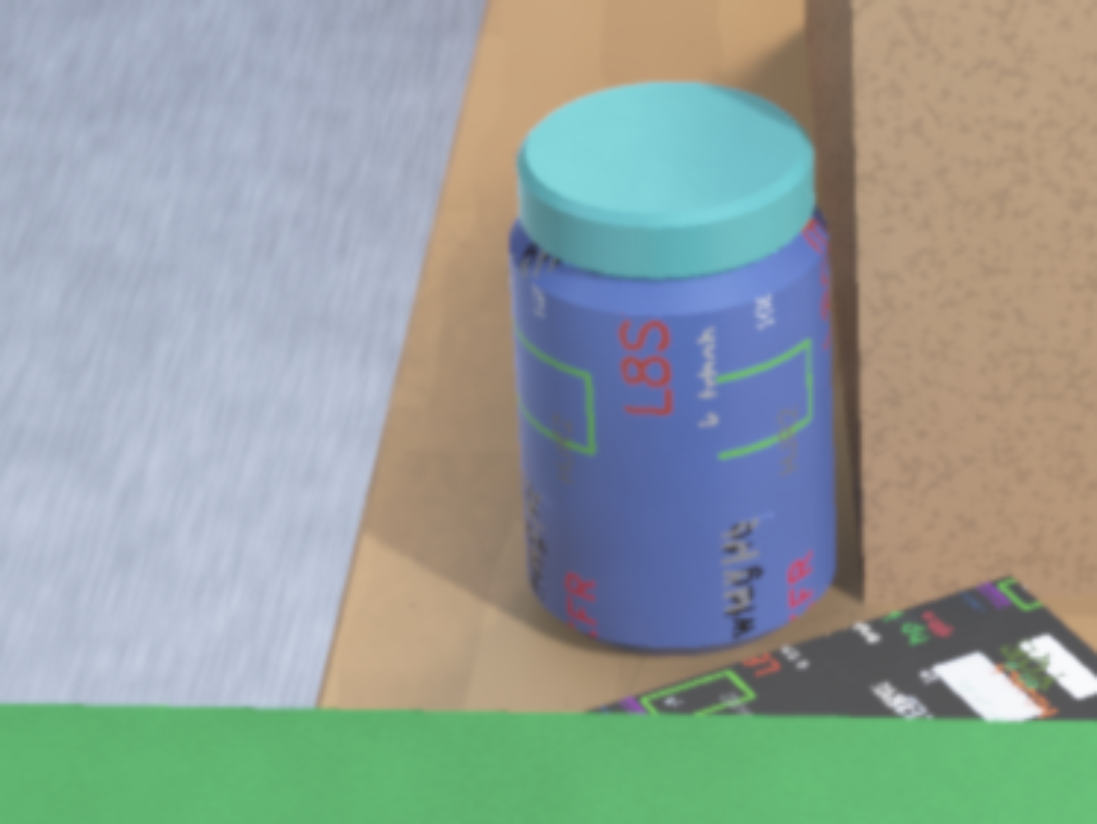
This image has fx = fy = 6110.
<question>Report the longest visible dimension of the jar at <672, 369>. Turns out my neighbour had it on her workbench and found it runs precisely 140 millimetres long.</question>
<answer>140 millimetres.</answer>
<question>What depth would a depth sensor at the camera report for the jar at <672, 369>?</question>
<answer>That's 1467 millimetres.</answer>
